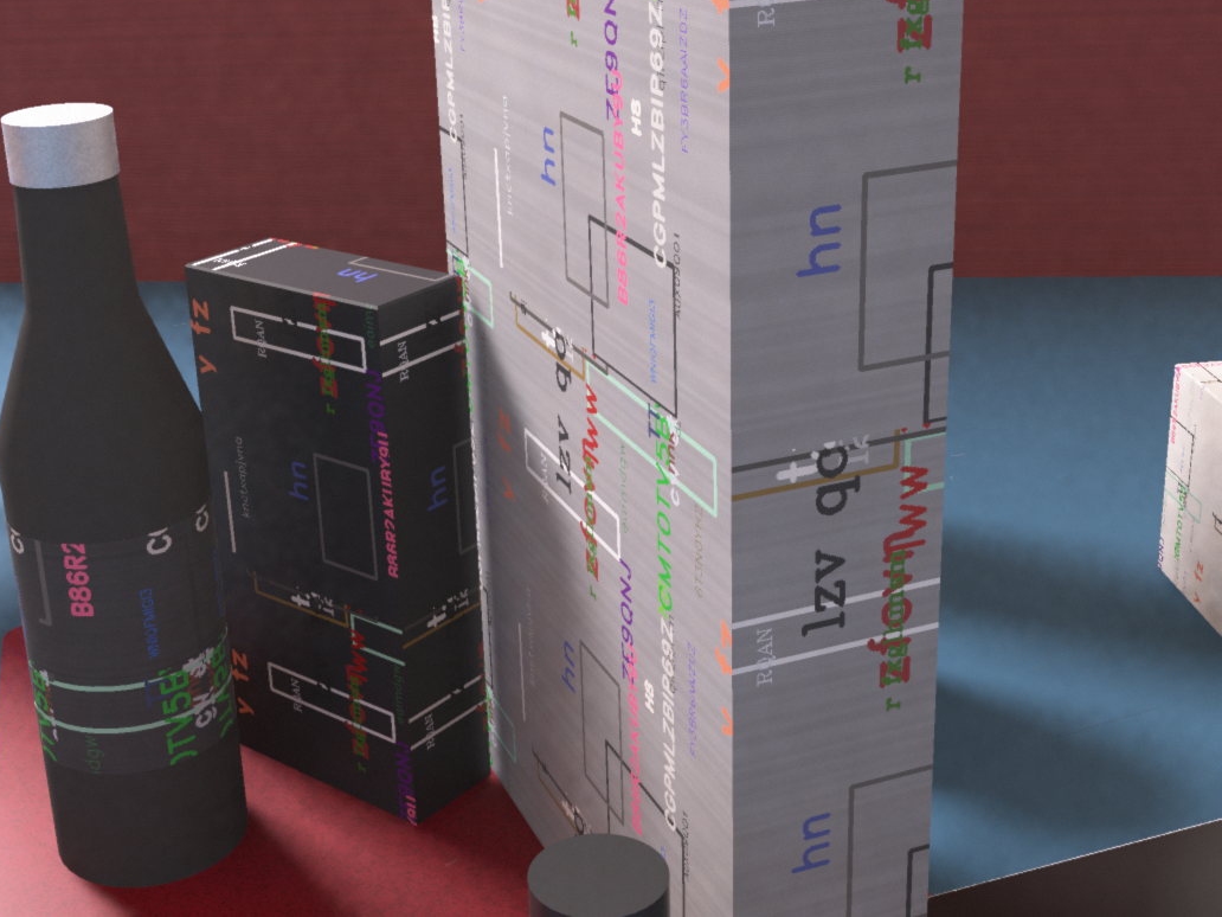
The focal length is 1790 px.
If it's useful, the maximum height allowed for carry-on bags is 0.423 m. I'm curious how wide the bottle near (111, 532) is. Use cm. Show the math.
Distance from the camera ≈ 51.8 cm
Edges: (4, 507), (209, 482)
Apparent size = sqrt((209 - 4)^2 + (507 - 482)^2) = 207 px
Physical size = distance from the camera * apparent size / focal length = 51.8 * 207 / 1790 = 6.0 cm
